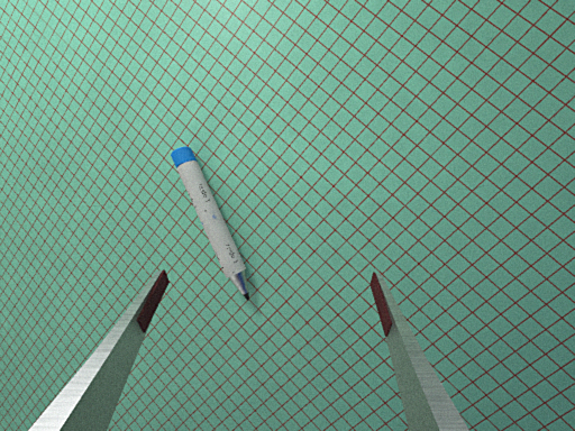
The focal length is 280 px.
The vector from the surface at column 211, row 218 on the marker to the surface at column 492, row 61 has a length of 215 mm.
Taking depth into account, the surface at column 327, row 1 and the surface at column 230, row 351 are 282 mm apart.
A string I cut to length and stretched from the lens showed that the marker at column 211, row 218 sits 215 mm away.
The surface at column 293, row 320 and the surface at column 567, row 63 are 242 mm apart.
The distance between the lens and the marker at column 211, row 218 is 215 mm.
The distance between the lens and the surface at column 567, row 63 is 162 mm.
